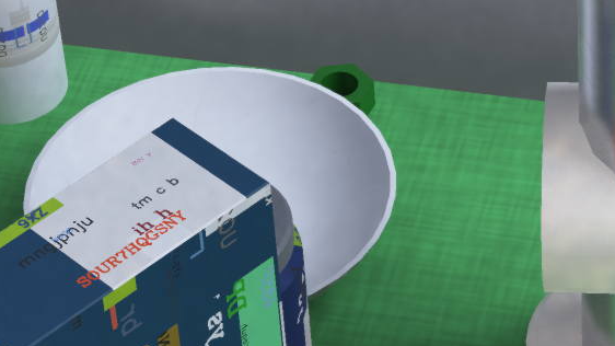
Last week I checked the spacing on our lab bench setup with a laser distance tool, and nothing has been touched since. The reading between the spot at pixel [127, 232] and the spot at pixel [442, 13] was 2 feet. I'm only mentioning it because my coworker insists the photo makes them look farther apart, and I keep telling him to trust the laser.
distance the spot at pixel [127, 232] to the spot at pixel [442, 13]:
2 feet
